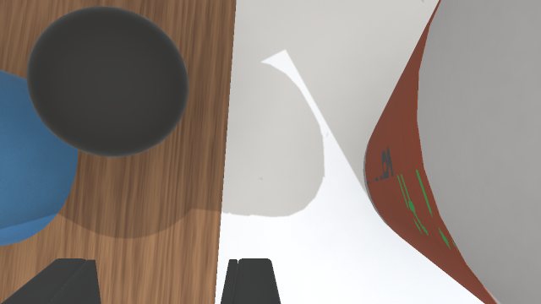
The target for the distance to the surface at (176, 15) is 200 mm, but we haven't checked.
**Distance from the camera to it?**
About 173 mm

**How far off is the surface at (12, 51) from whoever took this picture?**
About 189 mm

